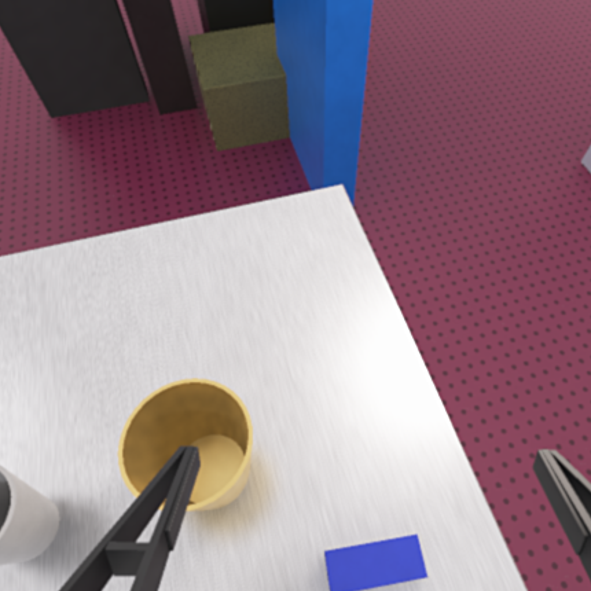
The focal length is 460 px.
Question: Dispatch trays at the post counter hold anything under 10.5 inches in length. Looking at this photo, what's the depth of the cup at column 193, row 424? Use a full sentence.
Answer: The range from the camera to the cup at column 193, row 424 is 14.8 inches.

